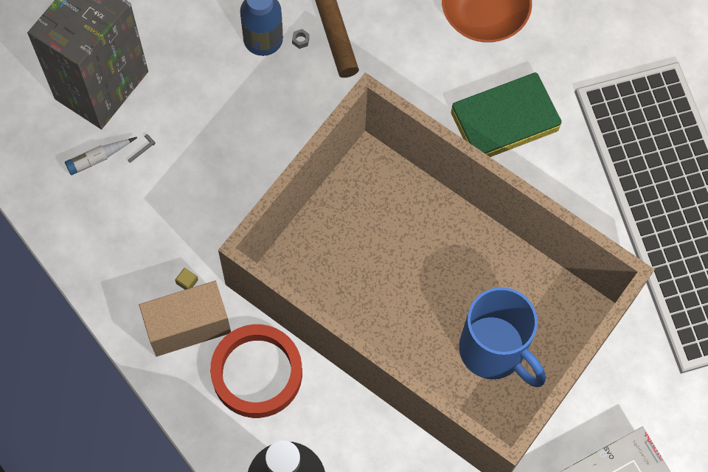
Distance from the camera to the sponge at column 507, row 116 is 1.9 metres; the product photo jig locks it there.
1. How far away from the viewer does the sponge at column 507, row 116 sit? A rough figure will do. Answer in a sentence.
The camera sees the sponge at column 507, row 116 at a depth of 1.9 metres.
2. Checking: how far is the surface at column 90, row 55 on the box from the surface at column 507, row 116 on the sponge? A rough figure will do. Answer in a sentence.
The distance from the surface at column 90, row 55 on the box to the surface at column 507, row 116 on the sponge is 0.5 metres.
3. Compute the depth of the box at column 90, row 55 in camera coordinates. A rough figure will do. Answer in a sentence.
The depth of the box at column 90, row 55 is 1.7 metres.
